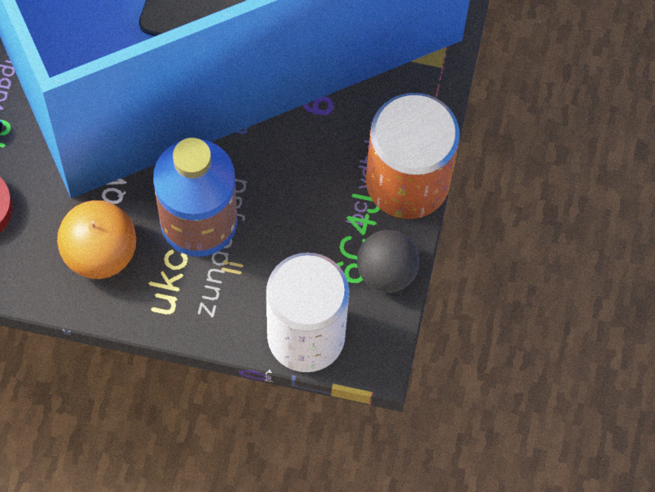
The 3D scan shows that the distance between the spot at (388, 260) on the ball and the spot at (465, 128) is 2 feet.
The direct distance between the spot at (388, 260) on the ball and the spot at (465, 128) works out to 2 feet.
